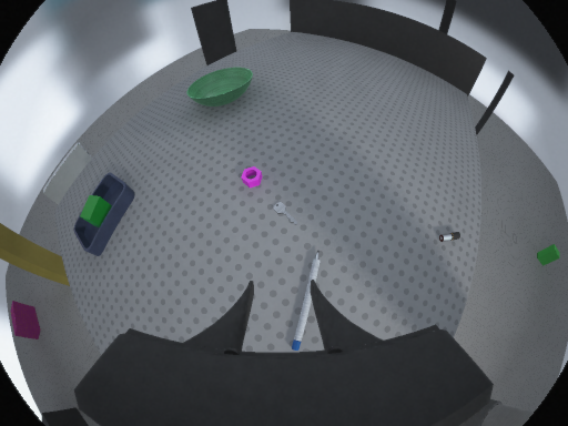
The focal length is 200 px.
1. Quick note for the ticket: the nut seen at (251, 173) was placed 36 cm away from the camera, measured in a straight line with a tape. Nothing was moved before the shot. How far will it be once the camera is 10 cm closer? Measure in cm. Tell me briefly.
That comes to 26 cm.
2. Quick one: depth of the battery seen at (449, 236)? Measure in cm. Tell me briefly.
That's 27.3 cm.
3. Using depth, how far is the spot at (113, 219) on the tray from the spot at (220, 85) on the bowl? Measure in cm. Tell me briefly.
I get 49.2 cm.
